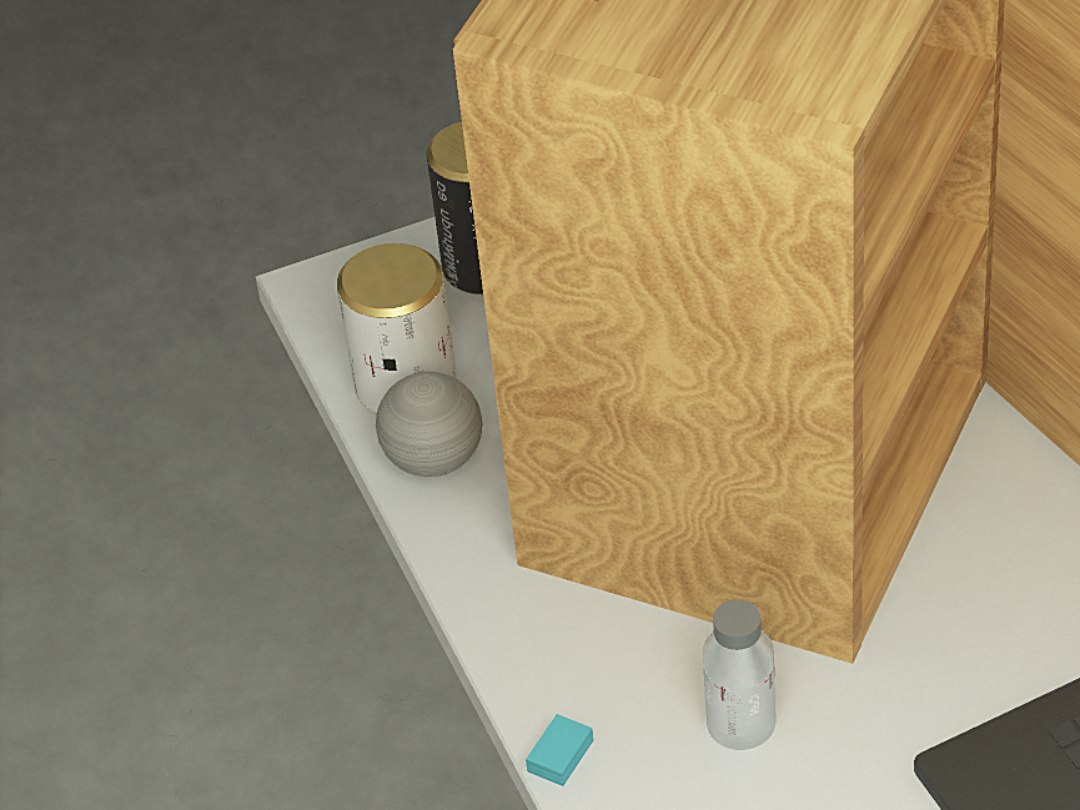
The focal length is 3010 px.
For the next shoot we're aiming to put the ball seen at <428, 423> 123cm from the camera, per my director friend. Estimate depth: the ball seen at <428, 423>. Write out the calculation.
Physical span ≈ 7.2 cm
Endpoints: (376, 423), (481, 423)
Apparent span = 481 - 376 = 105 px
Depth = focal length * physical span / apparent span = 3010 * 7.2 / 105 = 206.4 cm
